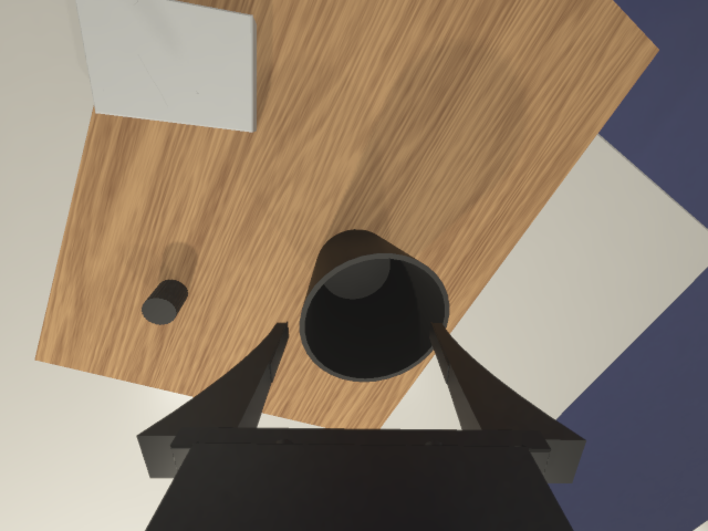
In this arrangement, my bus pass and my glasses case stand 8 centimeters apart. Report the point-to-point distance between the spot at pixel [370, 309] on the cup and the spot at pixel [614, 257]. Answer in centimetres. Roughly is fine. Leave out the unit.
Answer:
24
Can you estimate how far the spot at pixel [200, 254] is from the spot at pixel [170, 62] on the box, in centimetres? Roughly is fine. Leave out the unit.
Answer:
12
